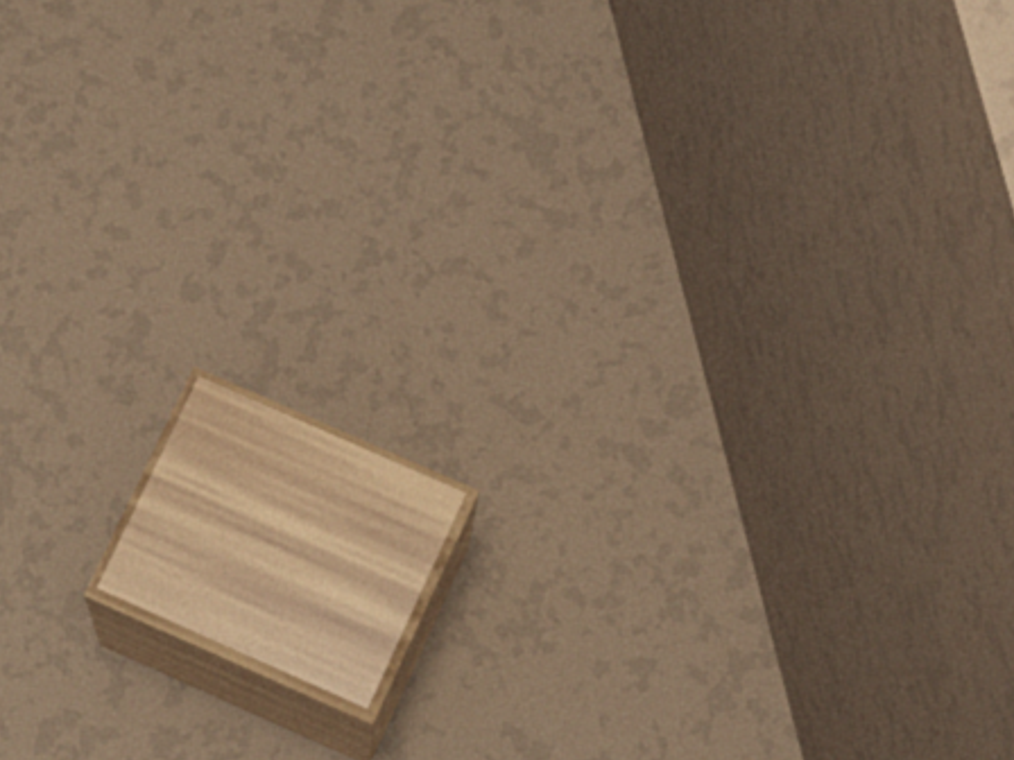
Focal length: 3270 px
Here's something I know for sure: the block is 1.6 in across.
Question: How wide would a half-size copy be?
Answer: 0.8 in

